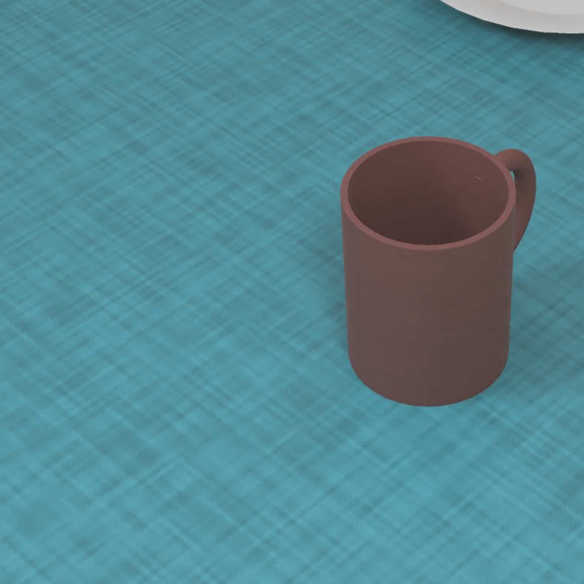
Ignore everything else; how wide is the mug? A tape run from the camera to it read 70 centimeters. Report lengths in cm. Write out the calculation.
Distance ≈ 70.0 cm (from the question)
Edge pixels: (343, 257), (511, 285)
Apparent span = √((511 − 343)² + (285 − 257)²) = 170 px
Focal length ≈ 1670 px
Actual span = distance × apparent span / focal length = 70.0 × 170 / 1670 = 7.1 cm
